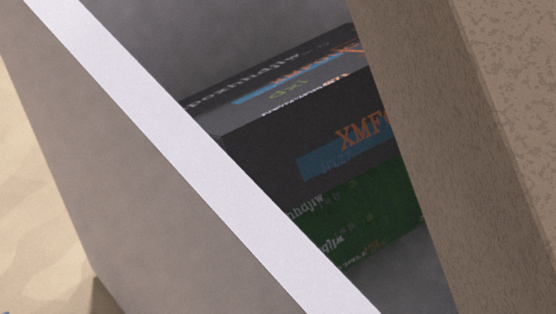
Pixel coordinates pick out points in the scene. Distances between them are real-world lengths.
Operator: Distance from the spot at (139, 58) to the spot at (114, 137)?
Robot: 12.2 cm.
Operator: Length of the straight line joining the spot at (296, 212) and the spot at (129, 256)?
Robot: 6.2 cm.
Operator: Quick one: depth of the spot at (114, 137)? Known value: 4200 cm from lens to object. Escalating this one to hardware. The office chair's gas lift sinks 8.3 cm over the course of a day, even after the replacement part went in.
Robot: I think there's been a mix-up: it looks like 36.3 cm, not 4200 cm.
